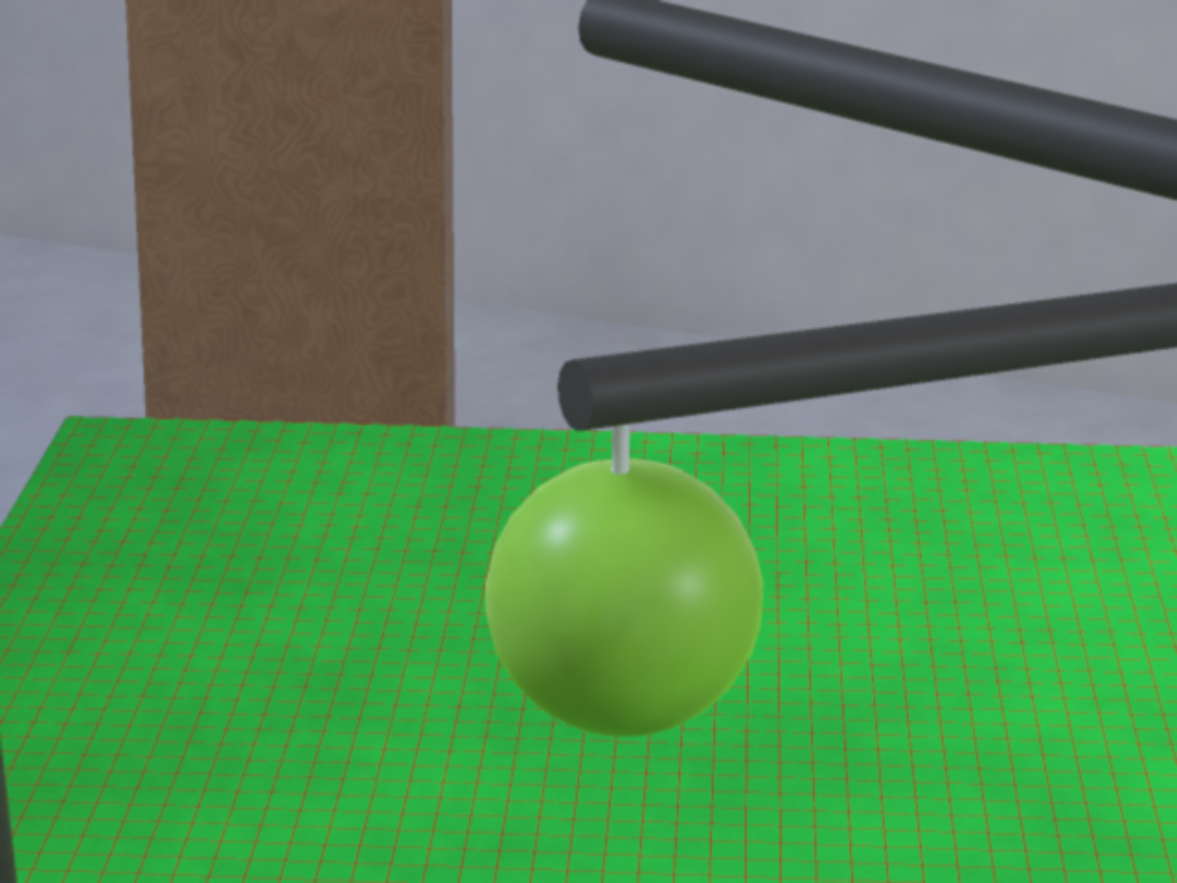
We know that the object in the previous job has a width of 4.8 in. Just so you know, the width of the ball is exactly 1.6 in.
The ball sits 17 in from the camera.
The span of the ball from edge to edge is 1.6 in.
